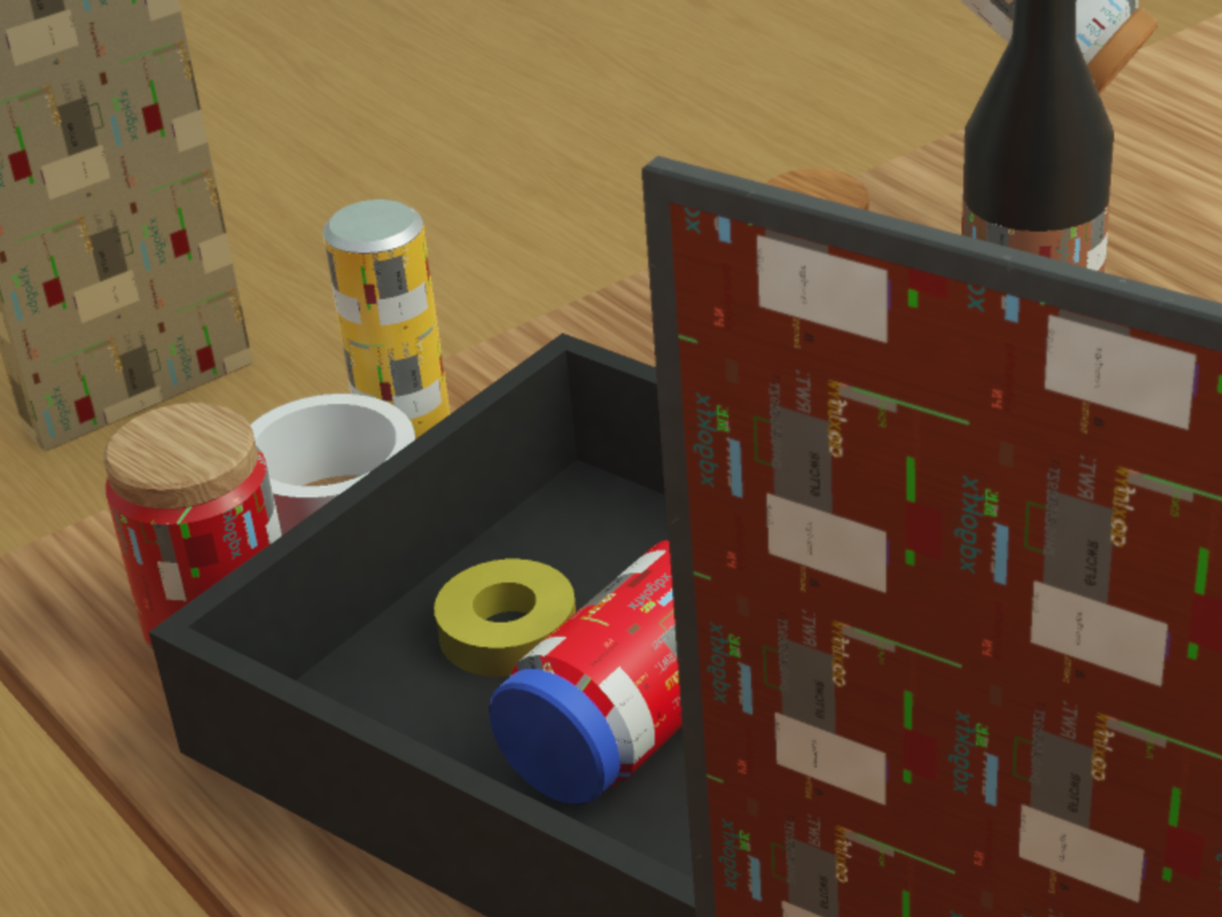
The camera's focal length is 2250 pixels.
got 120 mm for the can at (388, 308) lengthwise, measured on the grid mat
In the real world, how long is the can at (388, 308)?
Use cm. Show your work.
Actual span ≈ 12.0 cm, as given
Answer: 12.0 cm
